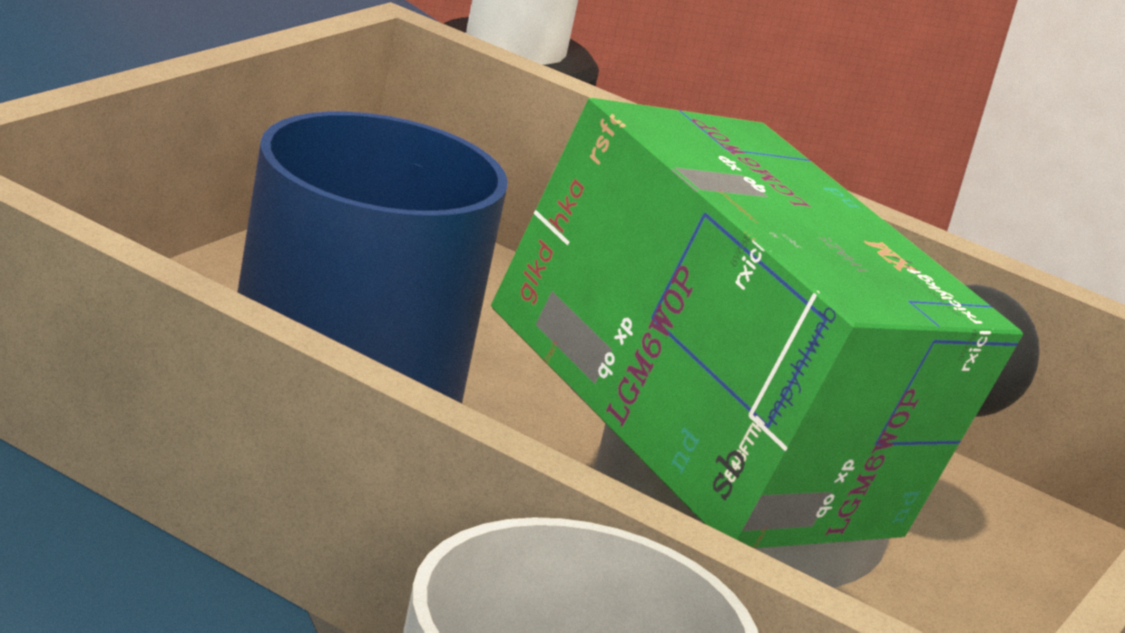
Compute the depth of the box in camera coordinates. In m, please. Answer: 0.548 m
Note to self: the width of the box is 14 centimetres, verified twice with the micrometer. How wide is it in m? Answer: 0.14 m
